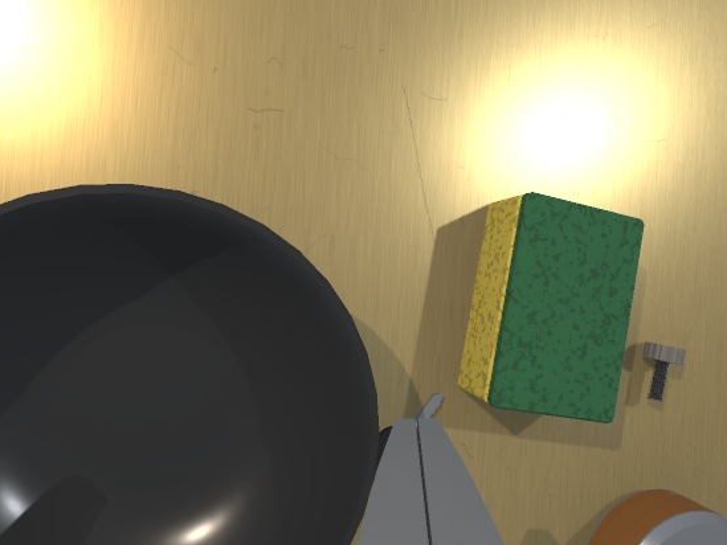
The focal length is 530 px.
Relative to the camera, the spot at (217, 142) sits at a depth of 23.2 cm.
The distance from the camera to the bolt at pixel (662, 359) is 26.4 cm.
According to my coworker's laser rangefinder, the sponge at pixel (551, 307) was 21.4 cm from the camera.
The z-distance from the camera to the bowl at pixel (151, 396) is 21.2 cm.
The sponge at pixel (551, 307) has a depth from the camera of 21.4 cm.
